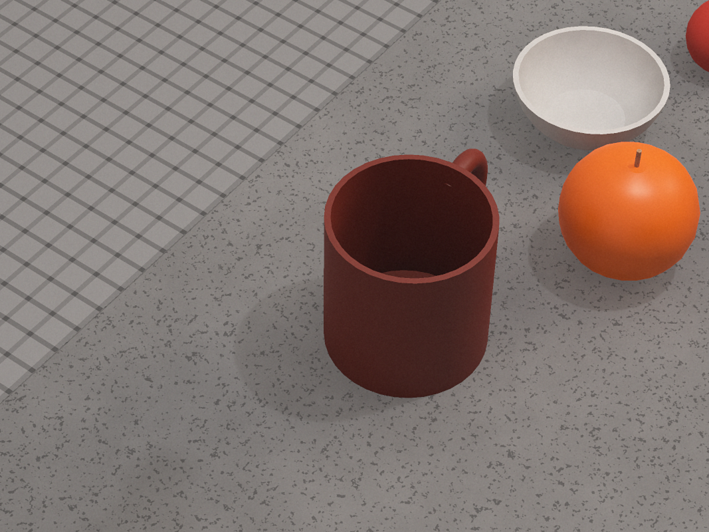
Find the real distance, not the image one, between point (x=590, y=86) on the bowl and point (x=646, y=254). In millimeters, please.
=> 155
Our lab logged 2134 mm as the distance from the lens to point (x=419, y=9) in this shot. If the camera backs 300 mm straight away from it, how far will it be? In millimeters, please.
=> 2434
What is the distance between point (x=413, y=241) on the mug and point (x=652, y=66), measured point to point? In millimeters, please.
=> 180
